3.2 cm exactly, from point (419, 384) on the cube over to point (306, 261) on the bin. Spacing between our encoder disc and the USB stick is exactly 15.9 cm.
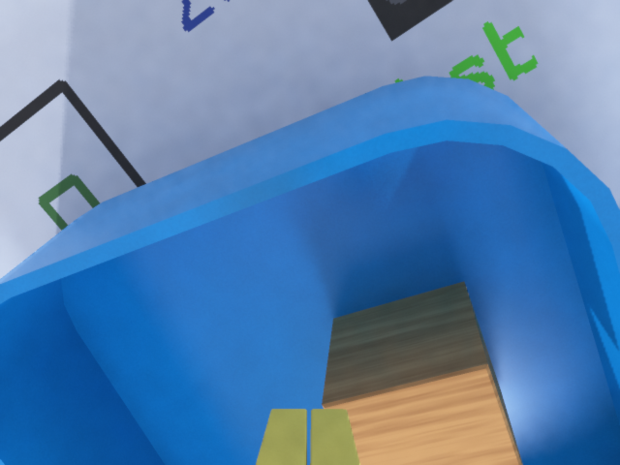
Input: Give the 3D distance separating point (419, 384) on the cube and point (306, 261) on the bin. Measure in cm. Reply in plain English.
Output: As the crow flies, point (419, 384) on the cube to point (306, 261) on the bin is 3.2cm.
